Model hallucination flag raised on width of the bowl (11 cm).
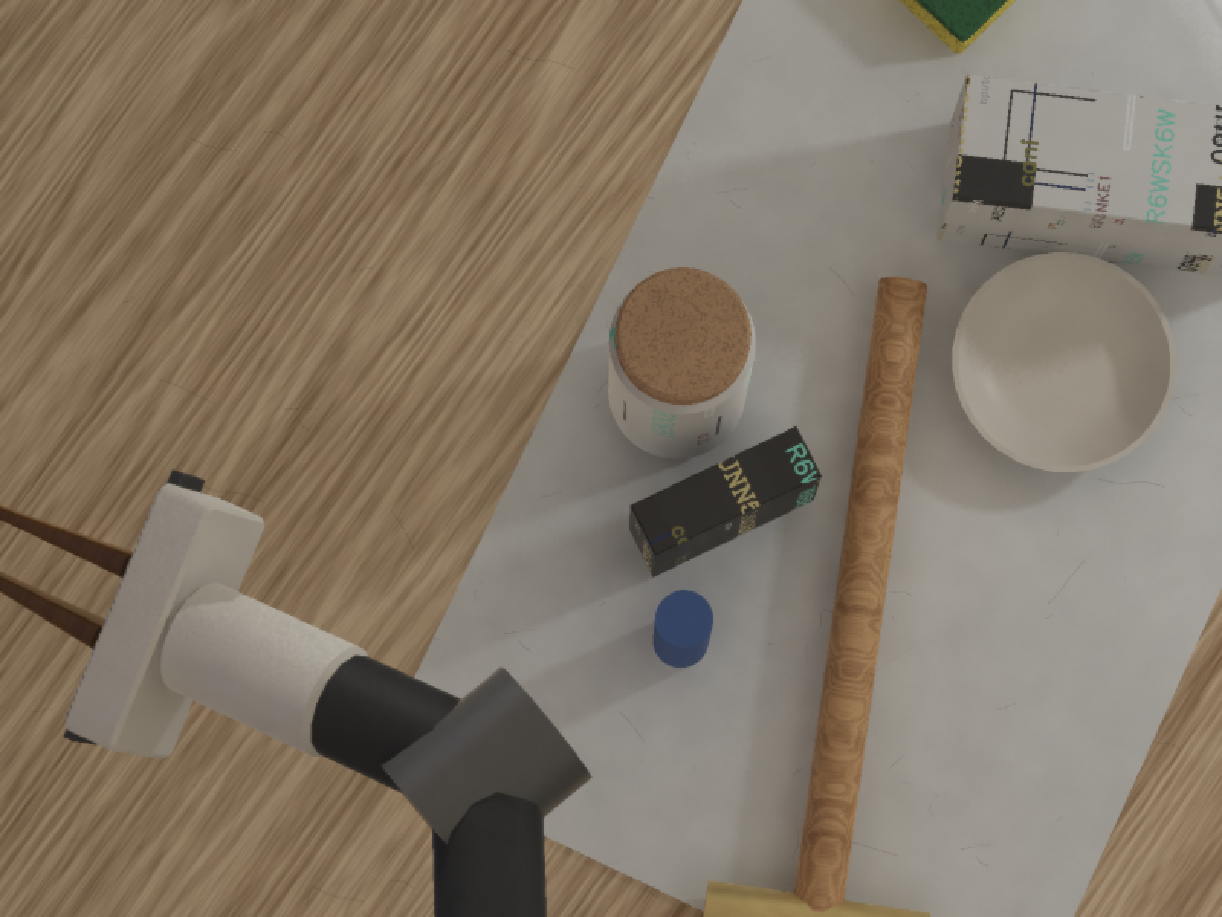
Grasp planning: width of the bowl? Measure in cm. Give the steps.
Depth ≈ 193.6 cm
Opposite edges: (952, 362), (1175, 362)
Span in pixels = 1175 − 952 = 223 px
Focal length ≈ 3850 px
True span = depth × span in pixels / focal length = 193.6 × 223 / 3850 = 11.2 cm
